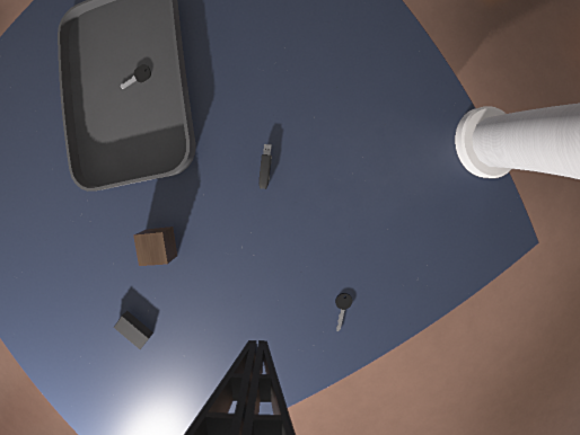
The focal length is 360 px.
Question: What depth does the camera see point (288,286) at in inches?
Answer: 17.3

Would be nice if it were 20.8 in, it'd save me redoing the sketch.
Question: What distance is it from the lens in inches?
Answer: 17.3

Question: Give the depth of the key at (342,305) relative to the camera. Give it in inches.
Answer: 17.3

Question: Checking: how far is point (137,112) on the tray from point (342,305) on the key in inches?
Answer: 13.9

